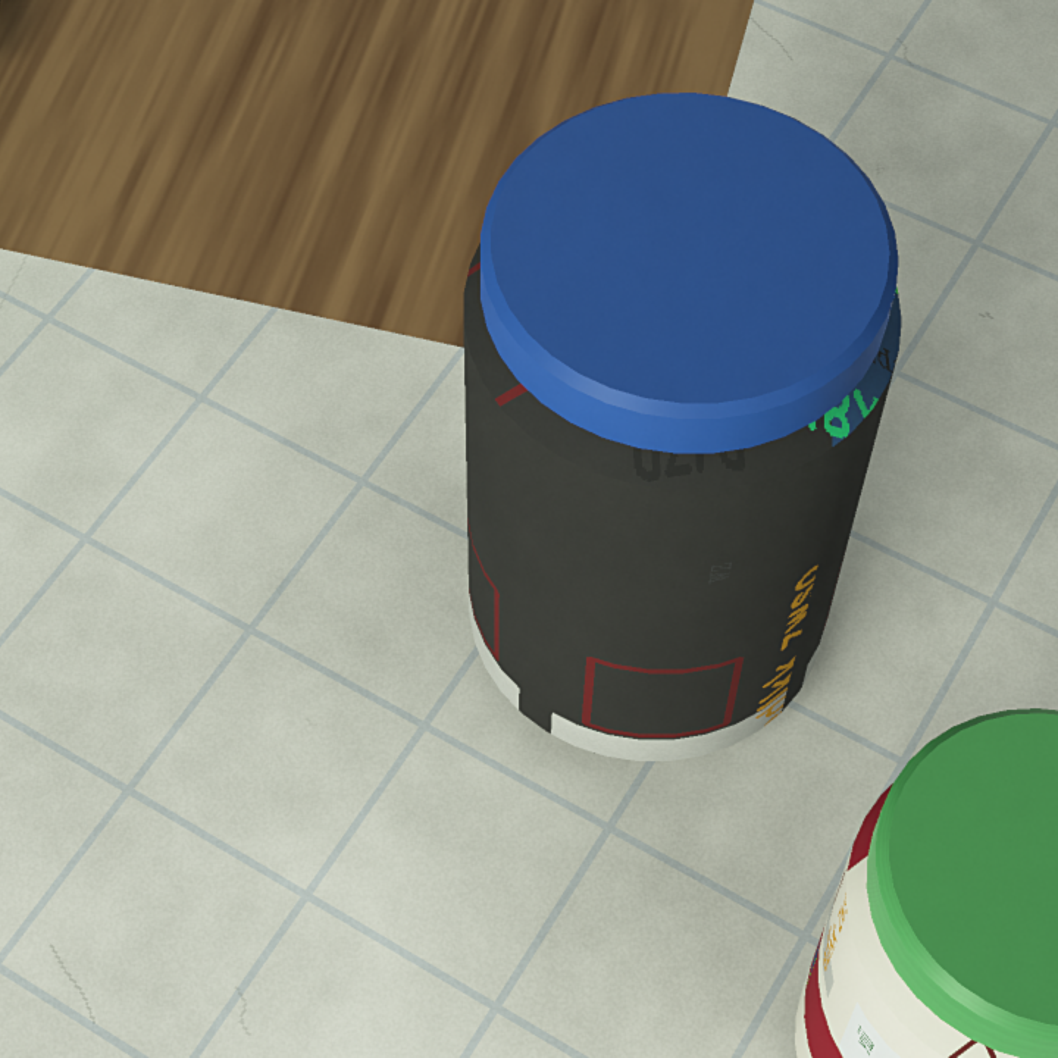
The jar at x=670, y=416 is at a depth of 386 millimetres.
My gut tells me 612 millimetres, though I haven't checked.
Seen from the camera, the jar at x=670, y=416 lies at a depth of 386 millimetres.
